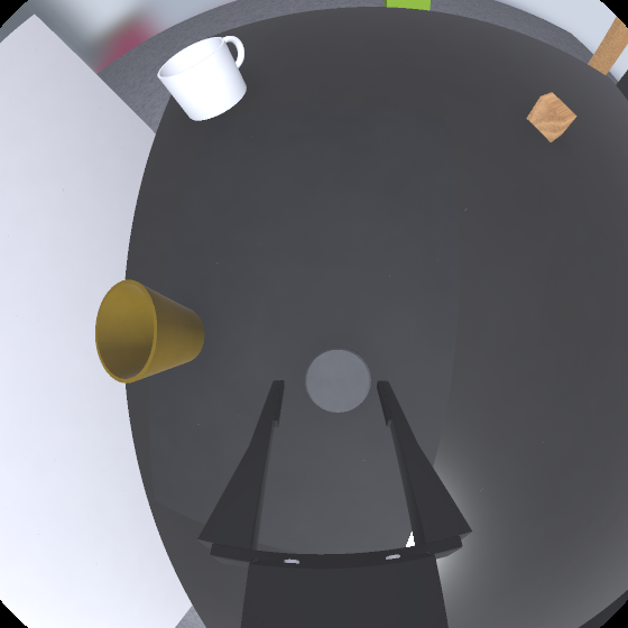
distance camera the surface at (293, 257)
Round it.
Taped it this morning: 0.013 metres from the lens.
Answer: I think there's been a mix-up: it looks like 0.22 metres, not 0.013 metres.
